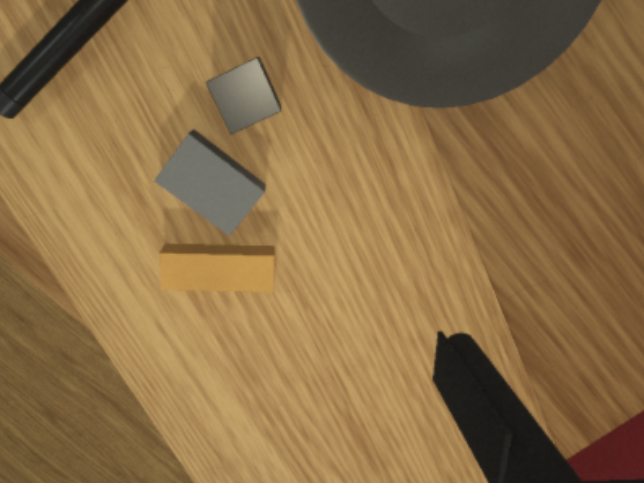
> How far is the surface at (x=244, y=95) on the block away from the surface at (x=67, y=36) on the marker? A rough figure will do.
10 cm
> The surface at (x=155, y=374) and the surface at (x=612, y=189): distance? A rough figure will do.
33 cm
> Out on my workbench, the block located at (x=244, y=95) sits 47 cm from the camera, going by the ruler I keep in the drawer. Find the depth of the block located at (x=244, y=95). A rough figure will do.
47 cm
